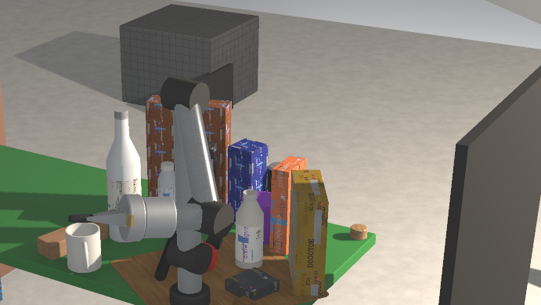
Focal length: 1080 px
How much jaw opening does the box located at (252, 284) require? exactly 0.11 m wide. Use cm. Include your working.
Real span ≈ 11.0 cm (your figure)
Answer: 11.0 cm
